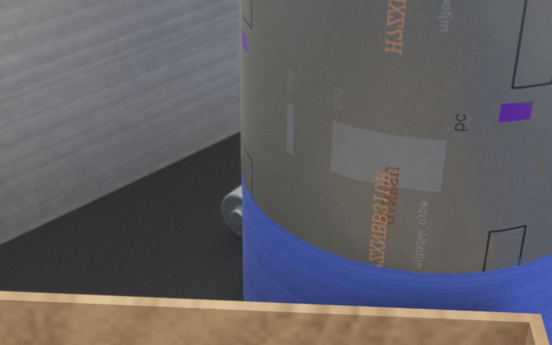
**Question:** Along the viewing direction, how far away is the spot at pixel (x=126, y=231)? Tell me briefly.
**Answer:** 27.6 centimeters or so.

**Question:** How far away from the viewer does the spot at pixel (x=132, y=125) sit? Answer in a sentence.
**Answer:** It's 29 centimeters away.

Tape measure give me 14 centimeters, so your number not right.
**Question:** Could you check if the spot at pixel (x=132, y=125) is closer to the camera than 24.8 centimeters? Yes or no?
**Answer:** Yes

